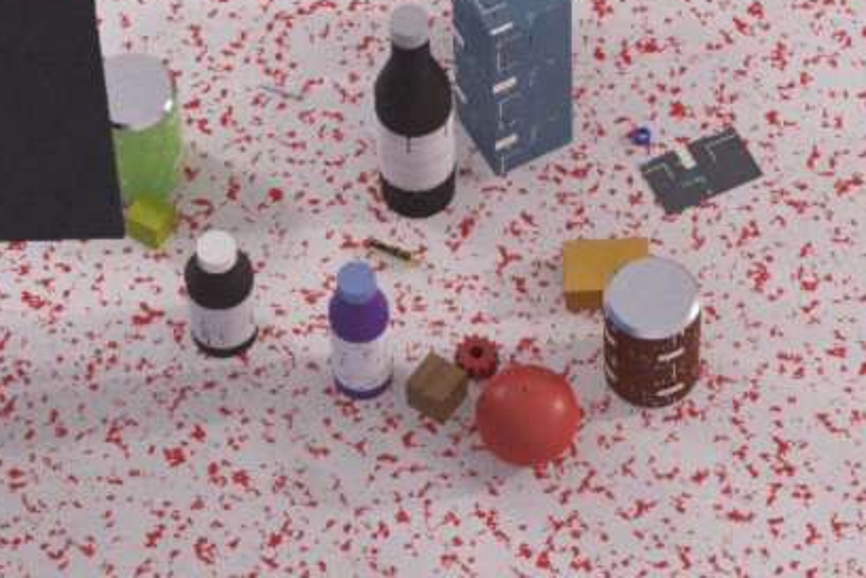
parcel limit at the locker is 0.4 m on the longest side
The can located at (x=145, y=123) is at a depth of 4.3 m.
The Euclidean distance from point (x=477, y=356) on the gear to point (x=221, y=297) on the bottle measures 0.2 m.
